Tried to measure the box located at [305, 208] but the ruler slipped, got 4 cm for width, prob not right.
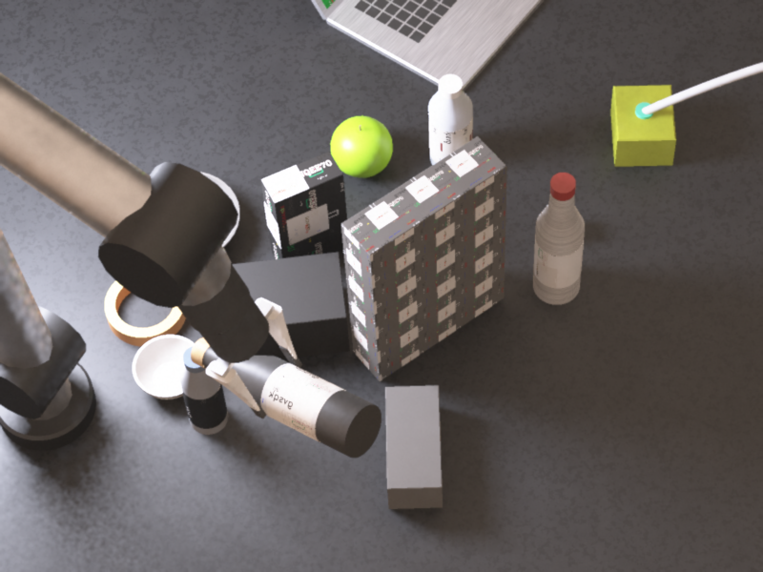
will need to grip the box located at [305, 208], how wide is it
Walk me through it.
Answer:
Depth ≈ 261.4 cm
Opposite edges: (266, 211), (344, 199)
Apparent size = √((344 − 266)² + (211 − 199)²) = 79 px
Focal length ≈ 2090 px
Real size = depth × apparent size ÷ focal length = 261.4 × 79 ÷ 2090 = 9.9 cm
